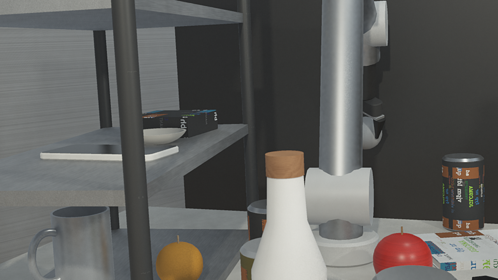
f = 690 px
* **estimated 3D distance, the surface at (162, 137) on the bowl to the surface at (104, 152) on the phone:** 11 centimetres
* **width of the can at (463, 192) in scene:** 6 centimetres
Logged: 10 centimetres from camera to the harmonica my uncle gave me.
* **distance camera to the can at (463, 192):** 111 centimetres
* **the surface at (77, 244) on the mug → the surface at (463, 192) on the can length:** 62 centimetres
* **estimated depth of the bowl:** 90 centimetres
